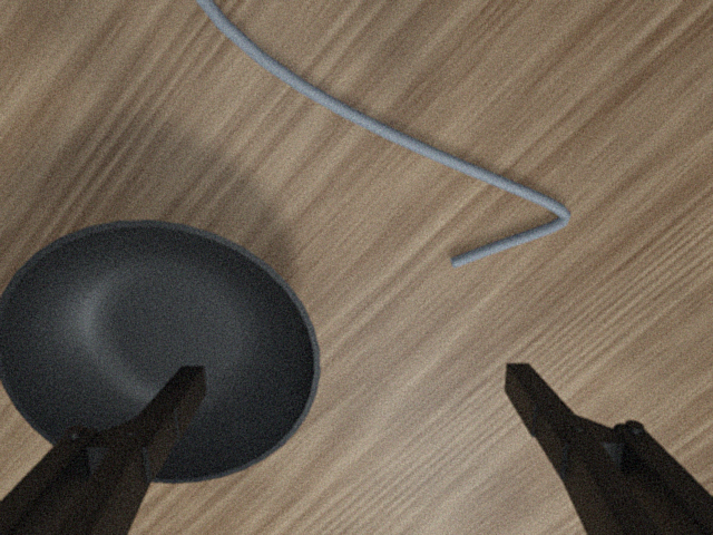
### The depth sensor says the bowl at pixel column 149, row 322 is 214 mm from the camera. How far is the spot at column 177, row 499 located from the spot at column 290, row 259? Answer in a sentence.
The straight-line distance between the spot at column 177, row 499 and the spot at column 290, row 259 is 156 mm.

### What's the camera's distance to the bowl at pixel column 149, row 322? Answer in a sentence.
The distance from the camera to the bowl at pixel column 149, row 322 is 214 mm.

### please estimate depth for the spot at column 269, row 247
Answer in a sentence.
The spot at column 269, row 247 is at a depth of 208 mm.

